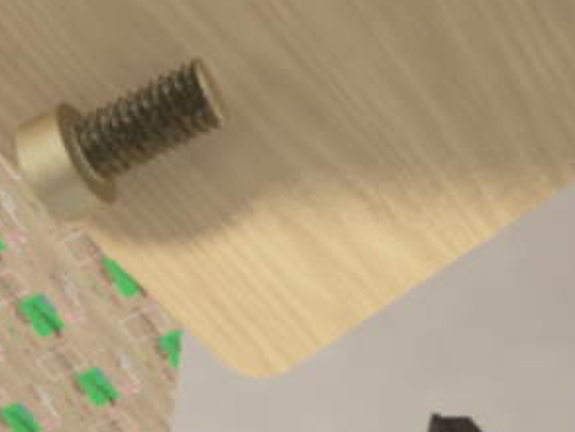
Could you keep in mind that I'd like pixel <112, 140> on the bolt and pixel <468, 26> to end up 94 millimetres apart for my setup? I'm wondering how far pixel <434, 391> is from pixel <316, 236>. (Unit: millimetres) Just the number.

191

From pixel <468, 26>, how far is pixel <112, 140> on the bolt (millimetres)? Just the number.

101

